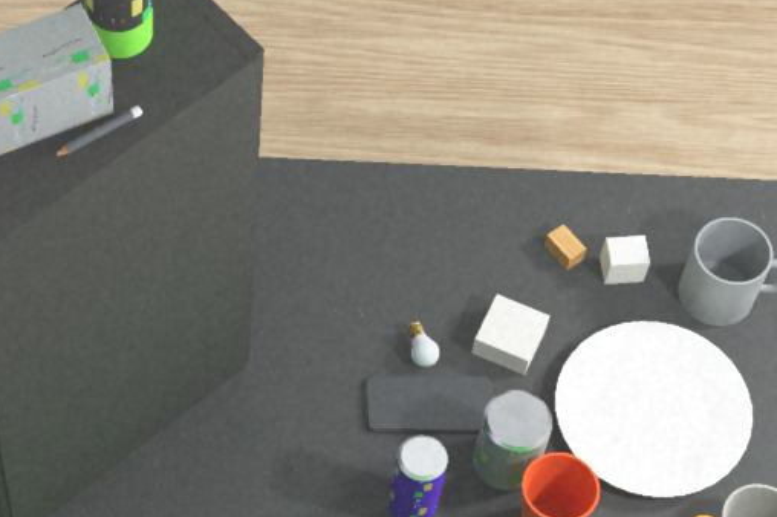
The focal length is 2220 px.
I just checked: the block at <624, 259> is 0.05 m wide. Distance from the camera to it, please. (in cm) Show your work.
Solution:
Real span ≈ 5.0 cm (as stated)
Edge pixels: (601, 261), (647, 258)
Span in the image = sqrt((647 - 601)^2 + (261 - 258)^2) = 46 px
Depth = focal length * real span / span in the image = 2220 * 5.0 / 46 = 241.3 cm
